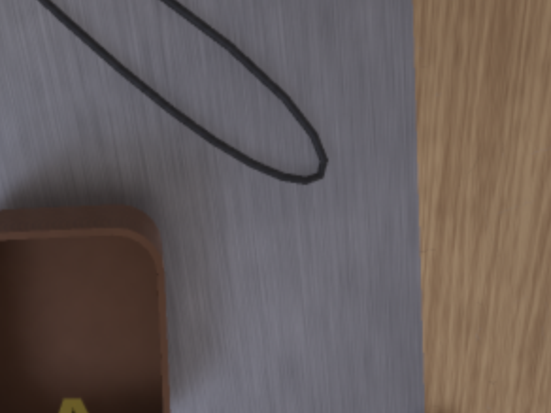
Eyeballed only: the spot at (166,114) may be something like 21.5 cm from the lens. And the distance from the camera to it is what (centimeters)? 28.4 cm
